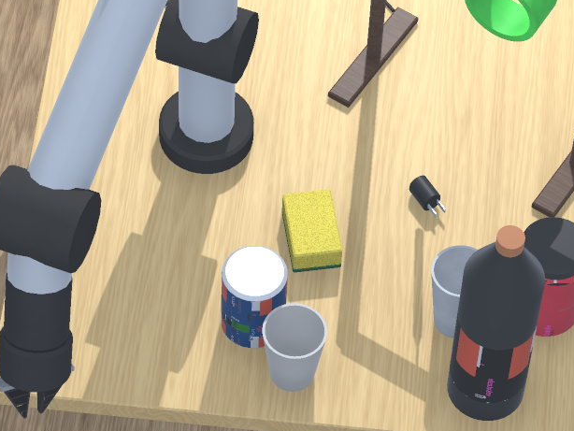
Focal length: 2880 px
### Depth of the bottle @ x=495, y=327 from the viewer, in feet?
10.1

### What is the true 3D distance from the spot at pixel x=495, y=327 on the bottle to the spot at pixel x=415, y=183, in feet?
1.2

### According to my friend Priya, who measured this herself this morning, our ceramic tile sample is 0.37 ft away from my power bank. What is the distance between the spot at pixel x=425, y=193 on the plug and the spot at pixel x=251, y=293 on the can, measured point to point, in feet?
1

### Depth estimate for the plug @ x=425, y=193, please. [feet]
11.1

